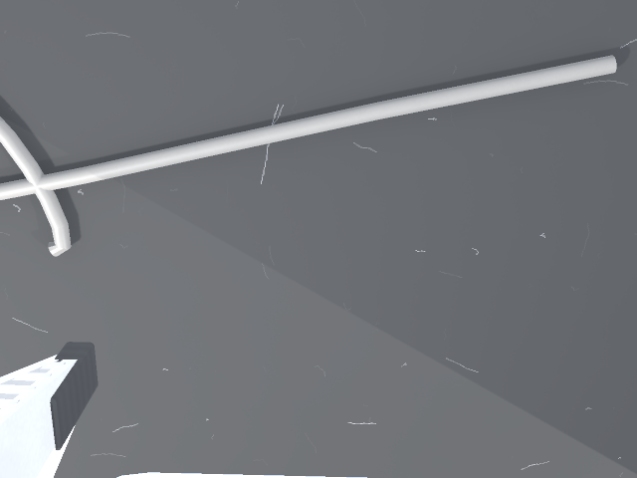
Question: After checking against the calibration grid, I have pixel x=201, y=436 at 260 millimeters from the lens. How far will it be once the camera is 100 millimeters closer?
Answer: 160 millimeters.

